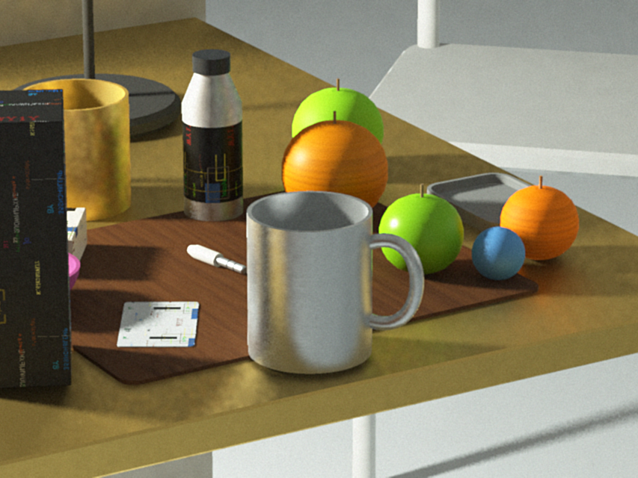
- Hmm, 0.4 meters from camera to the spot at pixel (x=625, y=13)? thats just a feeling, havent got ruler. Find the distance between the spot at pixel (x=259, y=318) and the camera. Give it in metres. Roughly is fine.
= 1.9
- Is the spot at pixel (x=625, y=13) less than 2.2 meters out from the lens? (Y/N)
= N.
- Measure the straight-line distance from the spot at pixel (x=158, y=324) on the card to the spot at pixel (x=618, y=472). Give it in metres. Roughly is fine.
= 1.6
